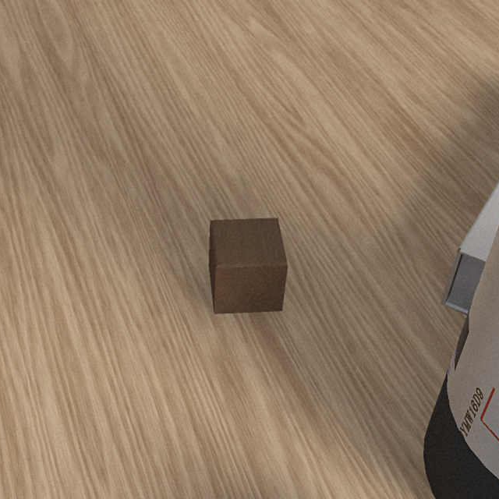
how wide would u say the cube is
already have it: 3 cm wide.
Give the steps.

Actual size = 3.0 cm (your figure)
No estimate is needed, so the answer is 3.0 cm.
